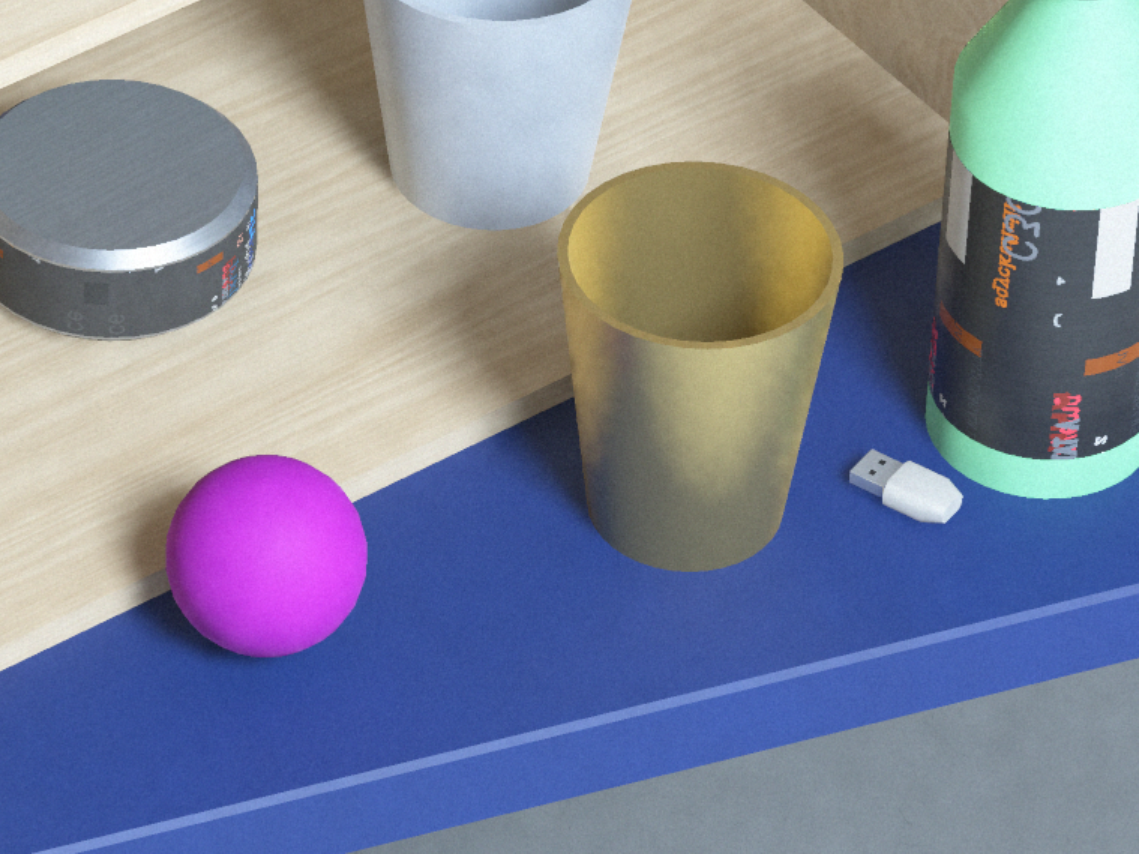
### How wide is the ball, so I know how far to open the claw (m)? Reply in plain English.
Approximately 0.06 meters.

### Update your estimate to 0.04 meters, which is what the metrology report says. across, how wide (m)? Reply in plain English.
No need to estimate: it's 0.04 meters.

